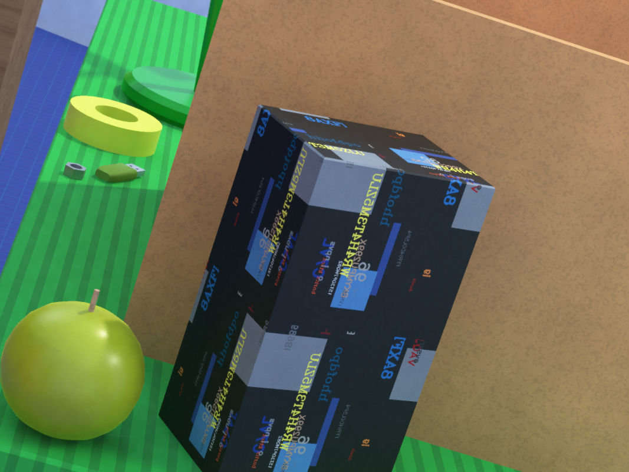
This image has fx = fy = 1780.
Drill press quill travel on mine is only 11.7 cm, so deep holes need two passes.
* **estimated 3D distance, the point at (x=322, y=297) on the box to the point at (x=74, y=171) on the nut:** 41.3 cm
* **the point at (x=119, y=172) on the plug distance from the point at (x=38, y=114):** 295.9 cm
